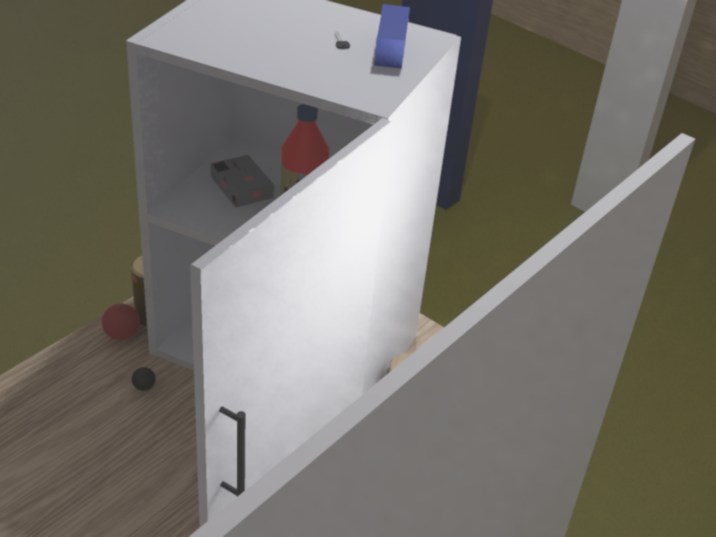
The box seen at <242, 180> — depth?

The distance from the camera to the box seen at <242, 180> is 1.63 m.

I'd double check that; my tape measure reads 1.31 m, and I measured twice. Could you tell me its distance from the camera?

Seen from the camera, the box seen at <242, 180> lies at a depth of 1.31 m.

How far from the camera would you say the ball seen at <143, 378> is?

The camera sees the ball seen at <143, 378> at a depth of 1.36 m.

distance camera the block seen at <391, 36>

Along the camera's viewing axis, the block seen at <391, 36> is 1.11 m out.

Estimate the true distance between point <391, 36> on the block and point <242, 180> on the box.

The 3D distance between point <391, 36> on the block and point <242, 180> on the box comes to 0.3 m.

